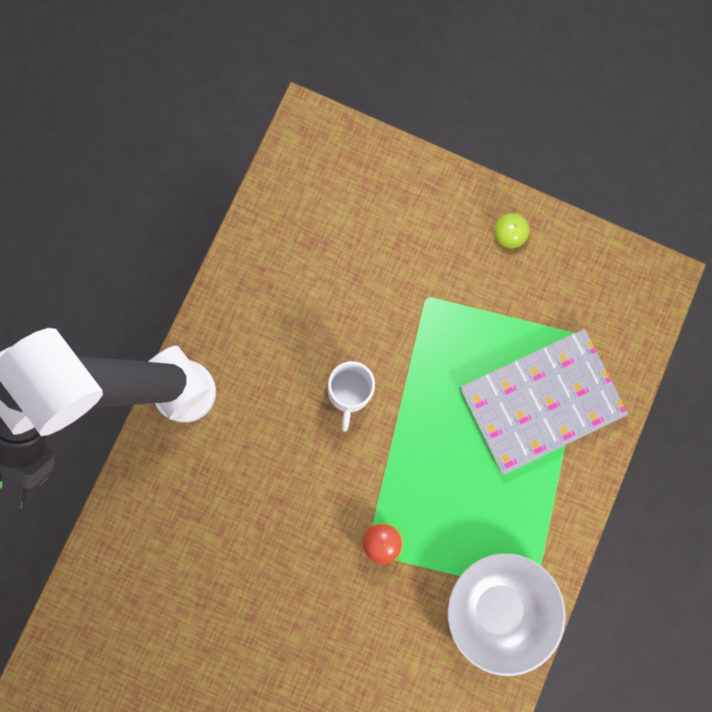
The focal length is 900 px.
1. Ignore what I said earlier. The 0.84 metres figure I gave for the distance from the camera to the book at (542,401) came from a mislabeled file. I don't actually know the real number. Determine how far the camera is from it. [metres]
1.53 metres, roughly.
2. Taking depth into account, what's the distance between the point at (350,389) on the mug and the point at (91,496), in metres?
0.47 metres
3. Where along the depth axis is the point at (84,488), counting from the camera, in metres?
That's 2.39 metres.
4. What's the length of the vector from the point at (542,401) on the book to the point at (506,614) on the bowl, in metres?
About 0.36 metres, straight-line.
